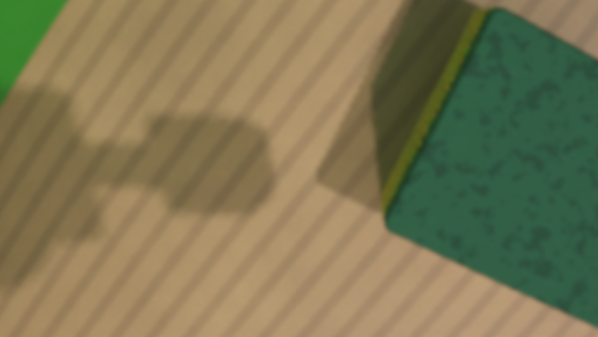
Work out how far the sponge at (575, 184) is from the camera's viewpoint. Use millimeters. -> 187
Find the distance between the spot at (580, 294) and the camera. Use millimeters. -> 194
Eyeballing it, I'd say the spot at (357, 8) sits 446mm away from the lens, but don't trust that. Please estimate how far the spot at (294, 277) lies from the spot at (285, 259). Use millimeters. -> 7
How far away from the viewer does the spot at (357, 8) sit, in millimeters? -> 211
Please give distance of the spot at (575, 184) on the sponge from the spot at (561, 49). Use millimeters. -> 37
